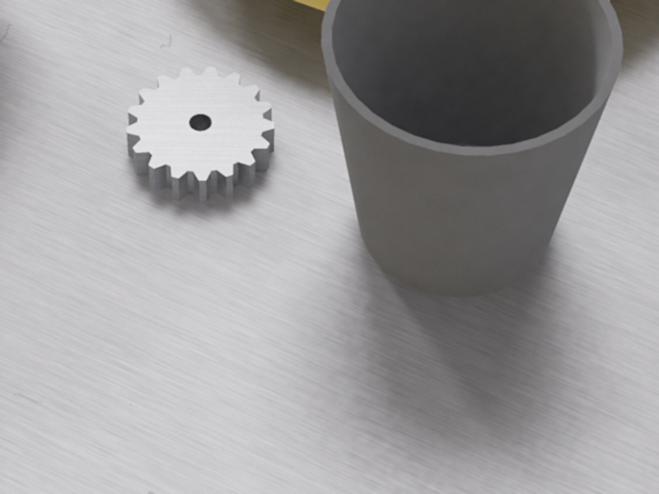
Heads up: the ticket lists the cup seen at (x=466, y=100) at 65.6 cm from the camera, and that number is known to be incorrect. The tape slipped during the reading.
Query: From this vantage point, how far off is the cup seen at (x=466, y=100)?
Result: Its depth is about 84.4 cm.
